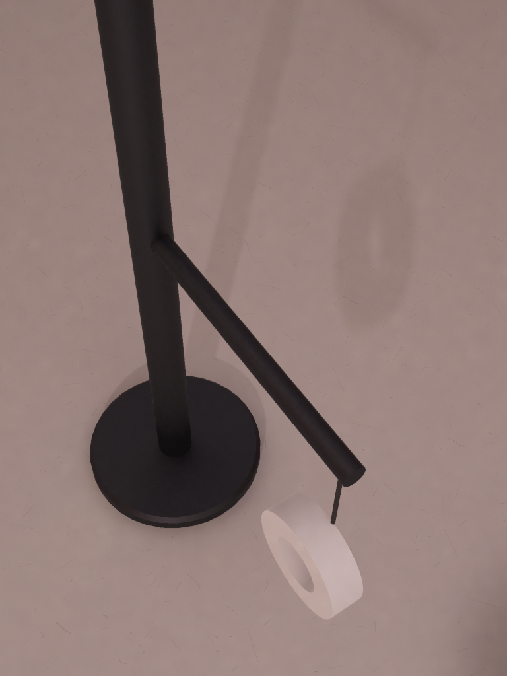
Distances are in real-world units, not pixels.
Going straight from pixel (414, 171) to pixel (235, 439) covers 13.6 inches.
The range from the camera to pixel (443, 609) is 23.6 inches.
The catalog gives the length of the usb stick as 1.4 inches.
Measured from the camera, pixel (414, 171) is 33.7 inches away.
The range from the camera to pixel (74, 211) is 32.2 inches.
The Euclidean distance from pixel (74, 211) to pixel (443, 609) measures 18.4 inches.
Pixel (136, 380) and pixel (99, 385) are 1.1 inches apart.
